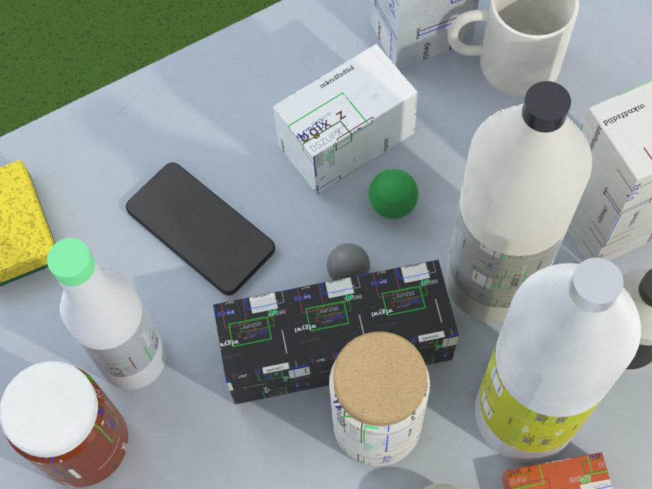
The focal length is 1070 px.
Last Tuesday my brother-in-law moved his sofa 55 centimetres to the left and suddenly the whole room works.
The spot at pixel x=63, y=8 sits 193.3 centimetres from the camera.
